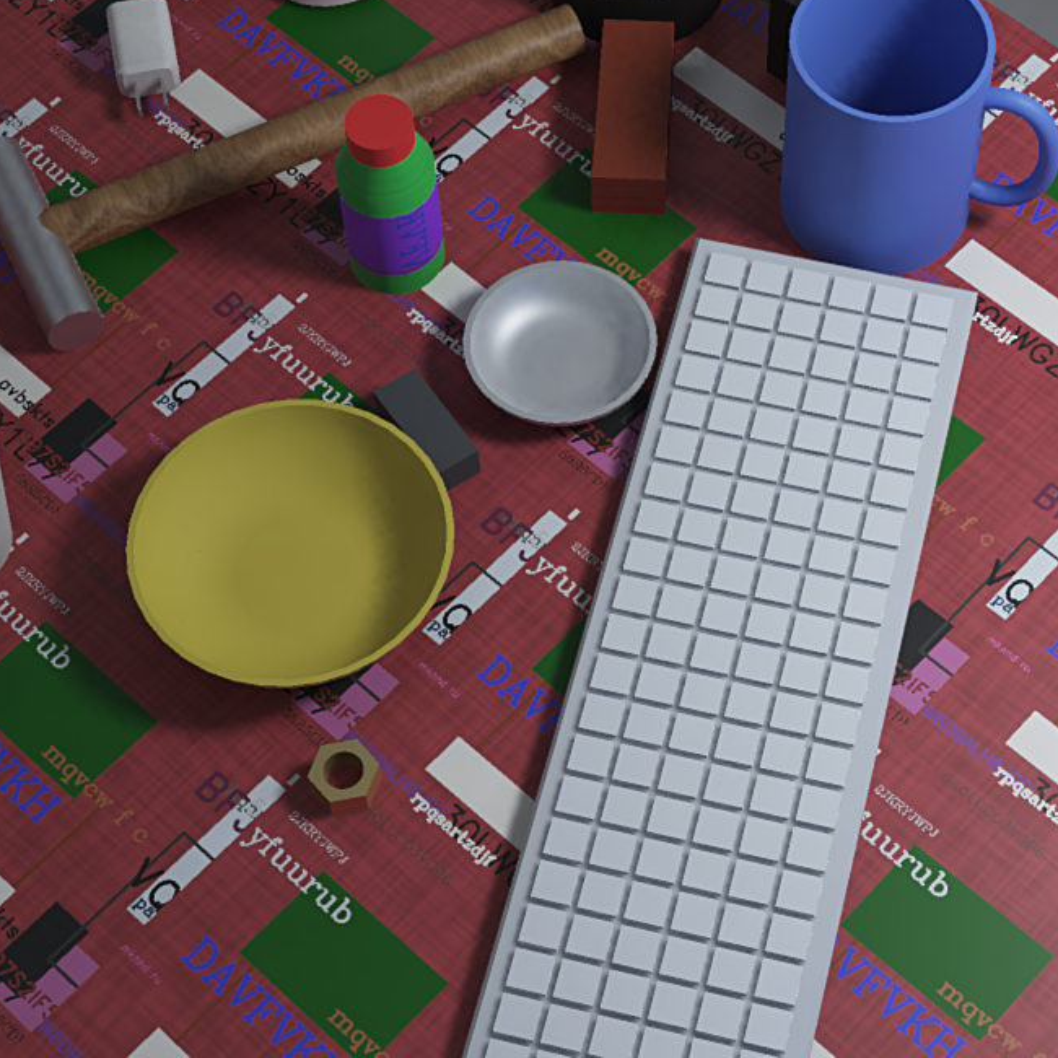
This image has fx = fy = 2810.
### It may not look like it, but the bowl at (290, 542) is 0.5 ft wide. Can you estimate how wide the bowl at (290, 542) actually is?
0.5 ft

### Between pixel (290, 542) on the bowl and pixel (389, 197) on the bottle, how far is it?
0.6 ft

